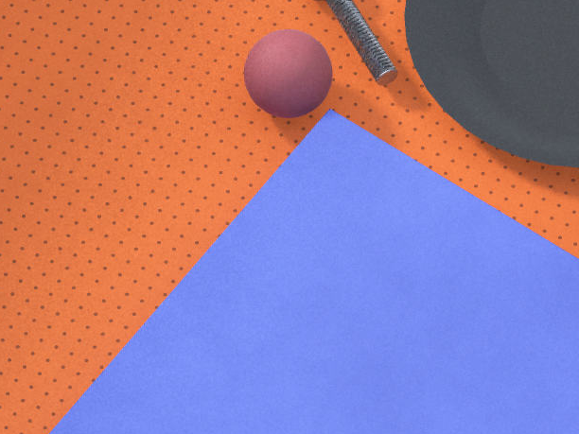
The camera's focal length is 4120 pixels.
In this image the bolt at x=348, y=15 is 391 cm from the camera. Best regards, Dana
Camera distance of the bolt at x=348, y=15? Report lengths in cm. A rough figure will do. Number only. 391
